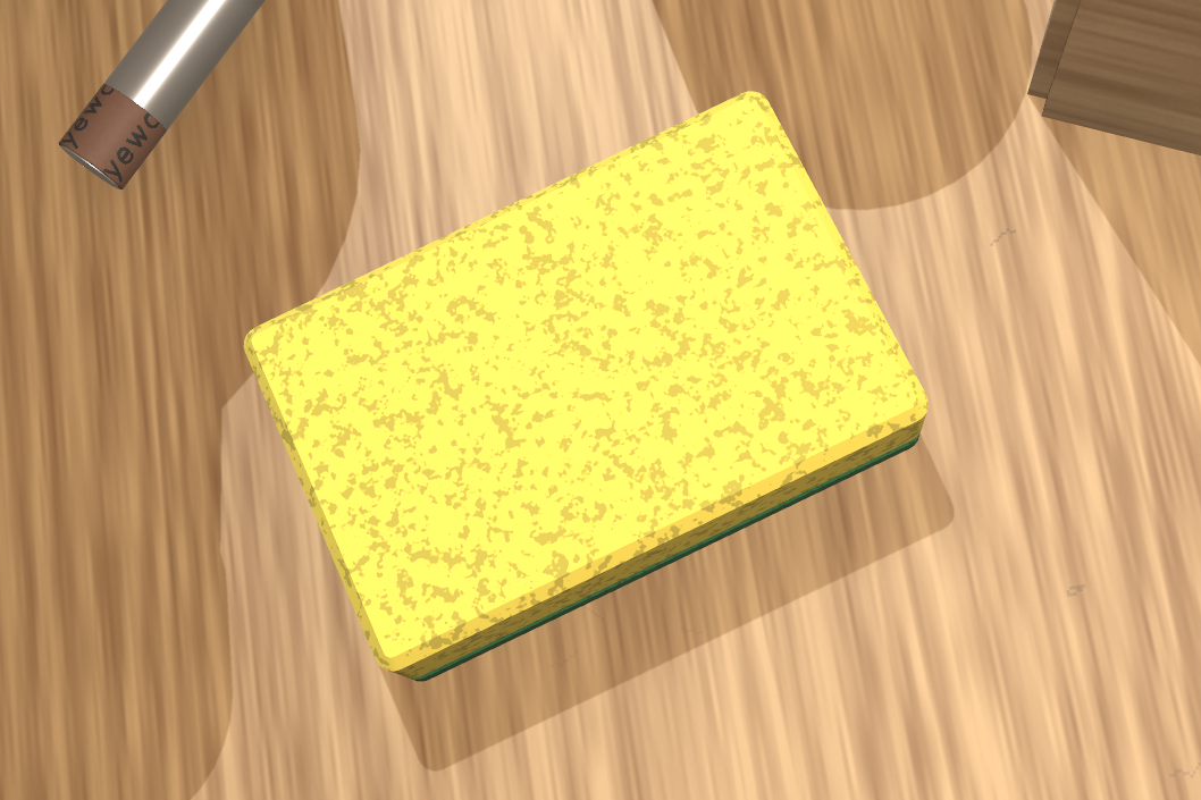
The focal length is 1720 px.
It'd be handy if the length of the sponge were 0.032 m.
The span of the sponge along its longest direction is 0.099 m.
